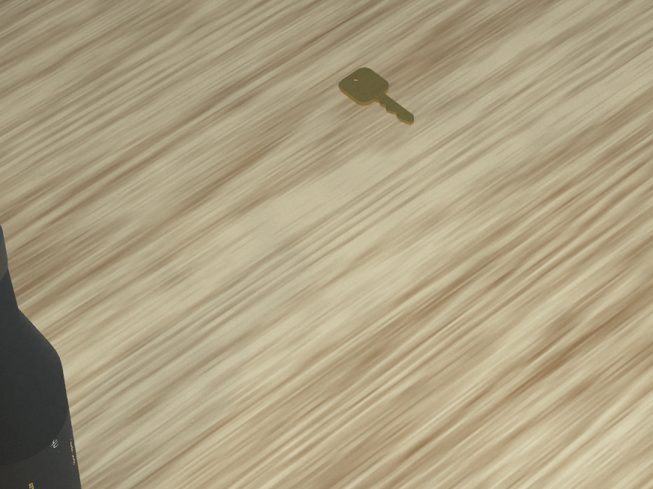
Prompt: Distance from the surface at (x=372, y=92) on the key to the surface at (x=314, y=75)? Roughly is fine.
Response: 4 cm.

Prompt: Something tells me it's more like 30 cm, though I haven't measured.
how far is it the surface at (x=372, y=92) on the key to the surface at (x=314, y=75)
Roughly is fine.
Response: 4 cm.

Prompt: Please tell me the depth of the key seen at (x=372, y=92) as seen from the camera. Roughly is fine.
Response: 119 cm.

